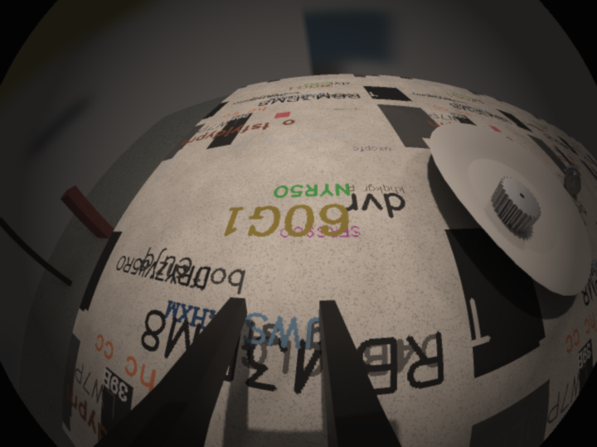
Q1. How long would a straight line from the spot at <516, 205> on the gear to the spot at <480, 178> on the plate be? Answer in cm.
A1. 5.6

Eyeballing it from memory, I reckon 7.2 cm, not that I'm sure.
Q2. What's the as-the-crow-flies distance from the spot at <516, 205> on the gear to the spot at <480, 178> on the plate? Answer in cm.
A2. 5.6

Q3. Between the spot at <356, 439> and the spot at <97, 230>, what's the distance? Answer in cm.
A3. 239.3

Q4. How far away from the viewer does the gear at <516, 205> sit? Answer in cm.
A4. 8.8

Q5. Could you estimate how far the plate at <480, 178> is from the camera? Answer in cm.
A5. 13.4

